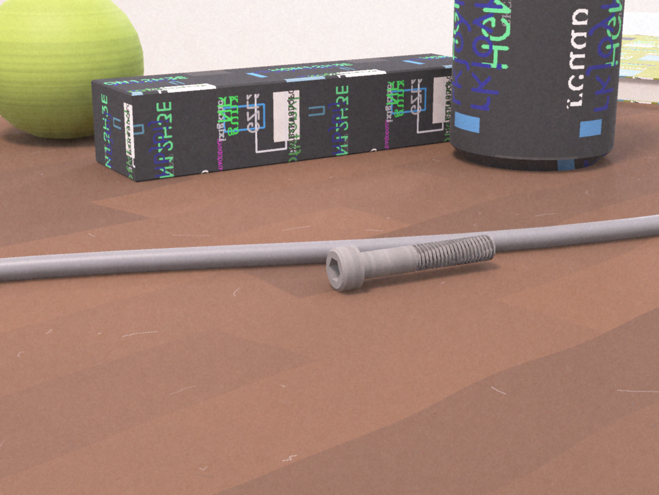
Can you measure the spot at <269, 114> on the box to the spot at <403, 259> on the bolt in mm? About 165 mm
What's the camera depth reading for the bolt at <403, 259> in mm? About 318 mm
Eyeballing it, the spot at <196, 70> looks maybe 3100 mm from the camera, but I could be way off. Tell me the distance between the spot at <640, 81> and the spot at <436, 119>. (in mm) About 174 mm
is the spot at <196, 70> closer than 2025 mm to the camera Nope
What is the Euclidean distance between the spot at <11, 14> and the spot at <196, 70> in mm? About 2583 mm
